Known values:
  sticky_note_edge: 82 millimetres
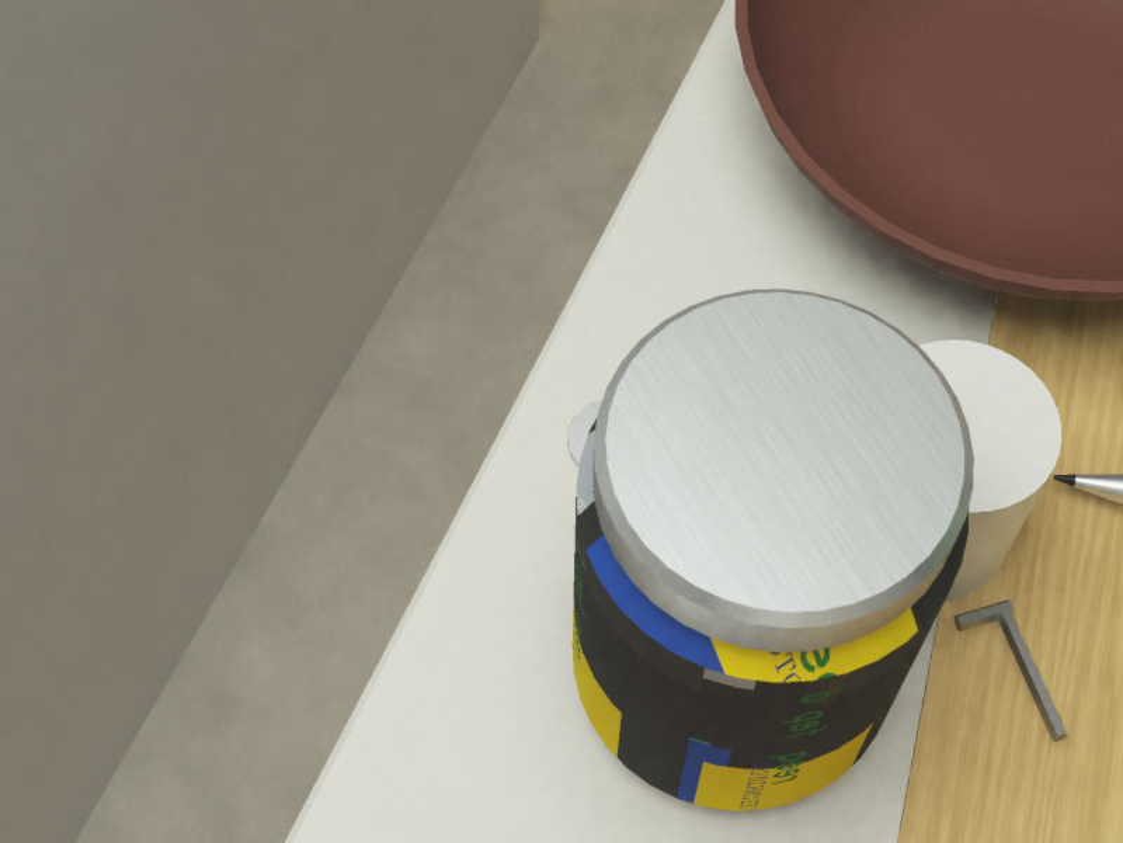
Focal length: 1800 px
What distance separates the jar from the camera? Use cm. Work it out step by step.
Actual span ≈ 6.7 cm
Endpoints: (576, 531), (958, 570)
Span in the image = √((958 − 576)² + (570 − 531)²) = 384 px
Depth = focal length × actual span / span in the image = 1800 × 6.7 / 384 = 31.4 cm
